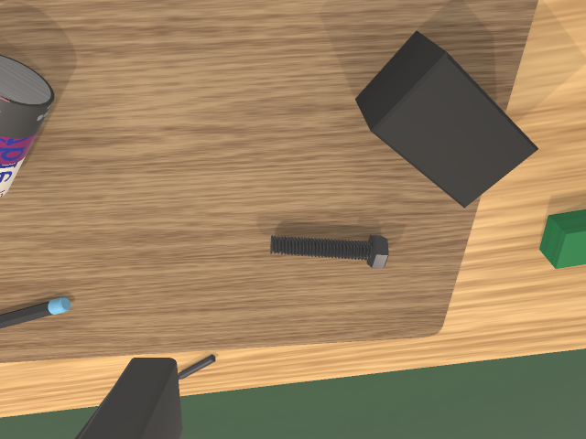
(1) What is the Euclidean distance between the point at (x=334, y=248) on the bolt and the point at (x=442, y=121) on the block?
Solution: 101 mm
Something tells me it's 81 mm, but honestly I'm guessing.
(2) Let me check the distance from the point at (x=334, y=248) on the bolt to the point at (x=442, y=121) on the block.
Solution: 101 mm
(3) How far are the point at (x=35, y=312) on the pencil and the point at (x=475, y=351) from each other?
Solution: 335 mm
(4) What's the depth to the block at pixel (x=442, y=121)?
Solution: 160 mm
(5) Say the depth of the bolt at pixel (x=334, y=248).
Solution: 235 mm
